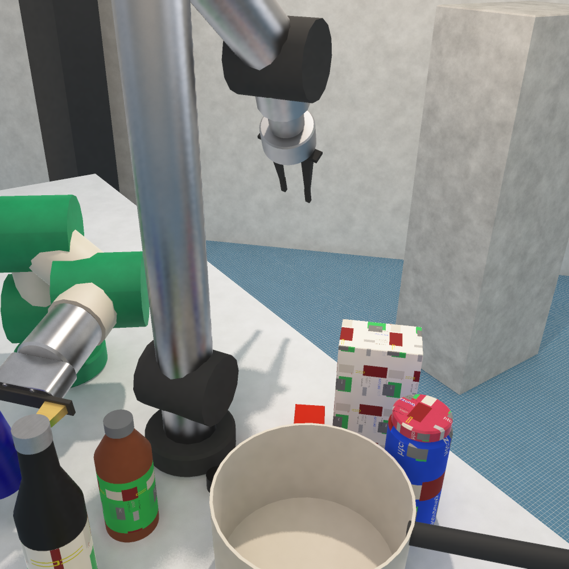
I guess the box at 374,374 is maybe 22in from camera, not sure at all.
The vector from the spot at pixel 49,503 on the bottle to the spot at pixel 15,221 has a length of 16in.
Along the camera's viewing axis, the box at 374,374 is 29in out.
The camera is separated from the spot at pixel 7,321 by 34in.
